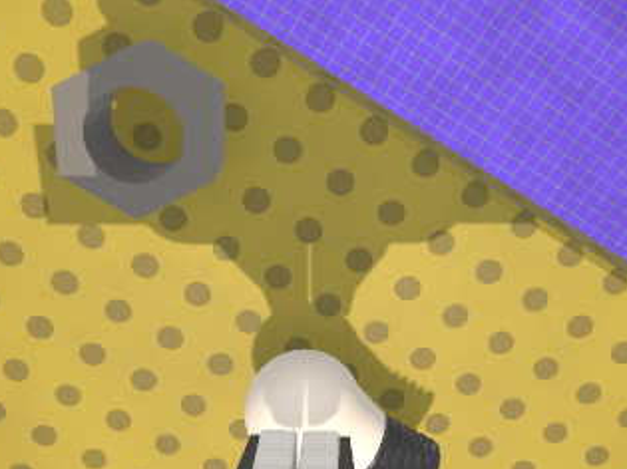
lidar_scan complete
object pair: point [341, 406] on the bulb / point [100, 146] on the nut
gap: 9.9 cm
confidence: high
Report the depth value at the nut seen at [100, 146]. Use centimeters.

18

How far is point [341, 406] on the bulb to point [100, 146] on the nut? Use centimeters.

9.9

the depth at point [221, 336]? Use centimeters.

21.5

